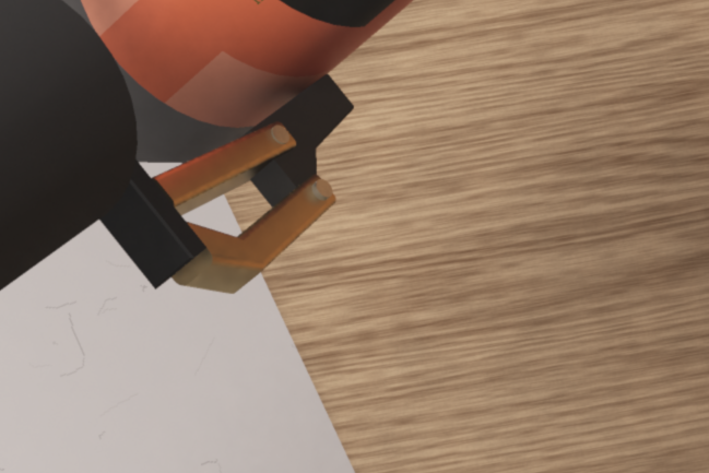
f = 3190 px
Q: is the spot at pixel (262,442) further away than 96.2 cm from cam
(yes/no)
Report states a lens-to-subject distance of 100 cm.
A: yes
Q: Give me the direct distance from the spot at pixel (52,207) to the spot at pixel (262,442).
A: 33.6 cm
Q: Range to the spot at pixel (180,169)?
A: 72 cm
